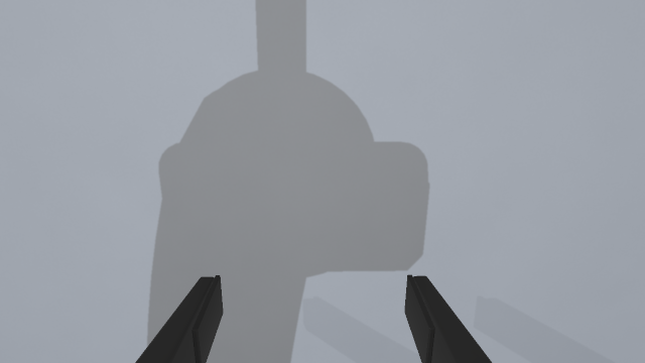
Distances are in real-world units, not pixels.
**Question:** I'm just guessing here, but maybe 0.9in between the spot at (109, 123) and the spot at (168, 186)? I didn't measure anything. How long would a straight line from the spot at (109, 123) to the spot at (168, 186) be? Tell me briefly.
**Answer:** Straight-line distance, the spot at (109, 123) to the spot at (168, 186): 1.1in.

